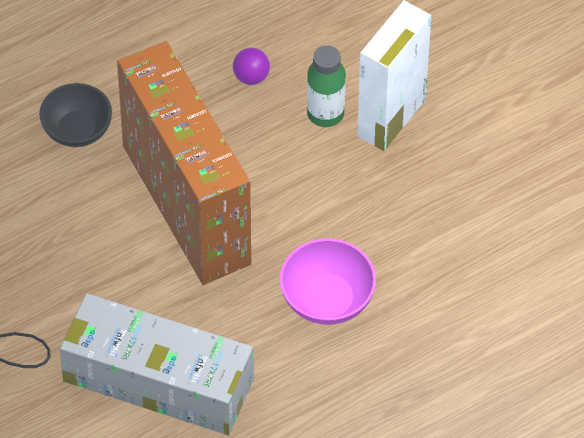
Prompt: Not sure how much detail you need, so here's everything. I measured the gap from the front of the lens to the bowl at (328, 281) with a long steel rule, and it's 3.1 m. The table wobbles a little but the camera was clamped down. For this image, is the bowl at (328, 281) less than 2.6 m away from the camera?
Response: no

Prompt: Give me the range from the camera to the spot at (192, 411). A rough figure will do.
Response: 3 m

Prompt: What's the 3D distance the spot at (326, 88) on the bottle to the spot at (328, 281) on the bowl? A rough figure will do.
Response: 0.2 m

